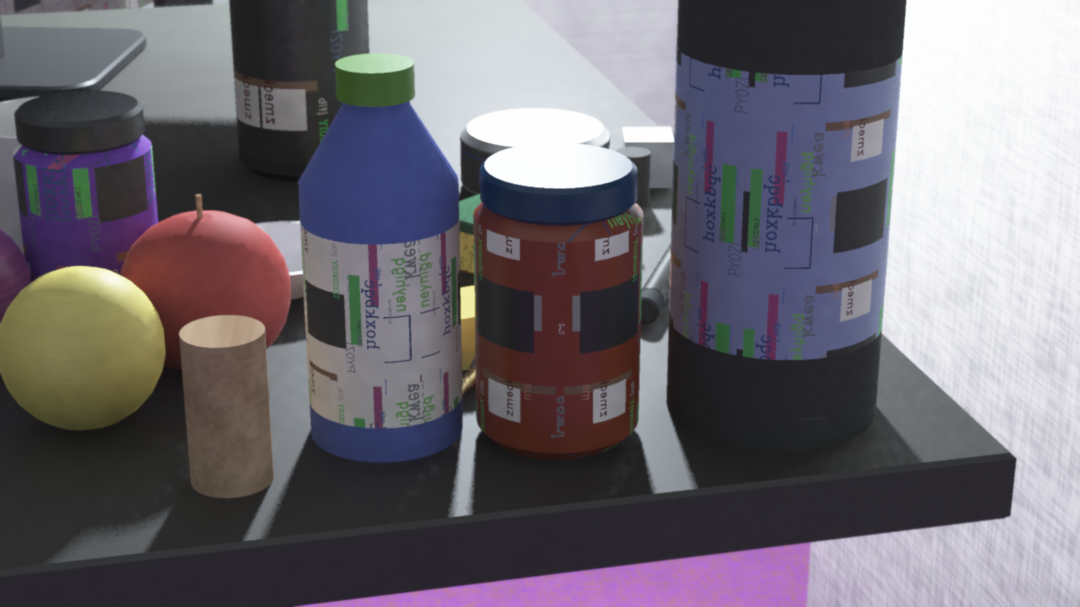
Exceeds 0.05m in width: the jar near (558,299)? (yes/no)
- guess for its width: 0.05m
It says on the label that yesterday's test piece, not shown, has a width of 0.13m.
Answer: yes
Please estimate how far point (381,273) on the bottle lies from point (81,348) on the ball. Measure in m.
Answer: 0.12m
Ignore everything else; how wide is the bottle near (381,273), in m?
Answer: 0.06m
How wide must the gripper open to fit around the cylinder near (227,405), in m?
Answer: 0.03m
